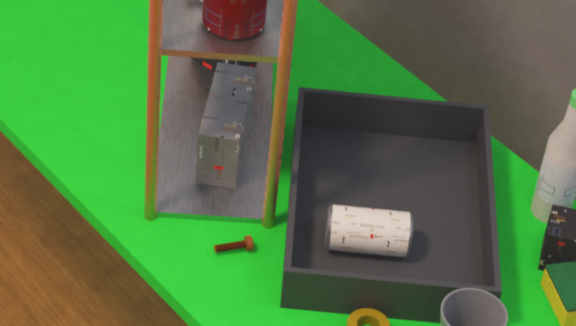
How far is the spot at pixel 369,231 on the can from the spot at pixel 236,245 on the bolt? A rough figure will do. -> Around 0.2 m.
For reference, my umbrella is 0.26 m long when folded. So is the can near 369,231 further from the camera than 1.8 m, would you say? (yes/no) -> Yes
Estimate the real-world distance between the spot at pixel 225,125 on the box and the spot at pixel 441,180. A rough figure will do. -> About 0.4 m, straight-line.
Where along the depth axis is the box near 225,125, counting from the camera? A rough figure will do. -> Close to 2.2 m.
